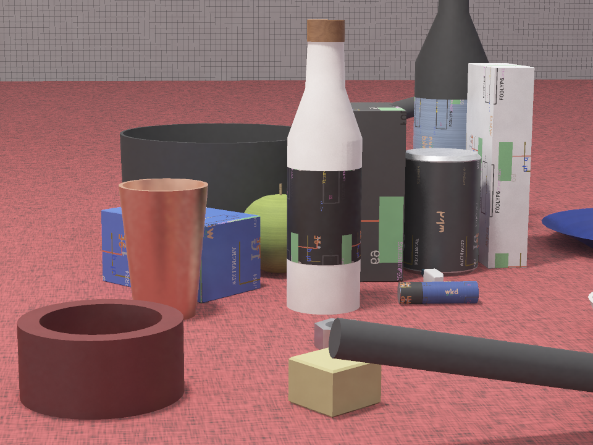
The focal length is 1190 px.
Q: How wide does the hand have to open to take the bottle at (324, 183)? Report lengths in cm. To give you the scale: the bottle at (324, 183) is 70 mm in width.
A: 7 cm
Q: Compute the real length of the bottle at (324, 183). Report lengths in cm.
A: 27.5 cm
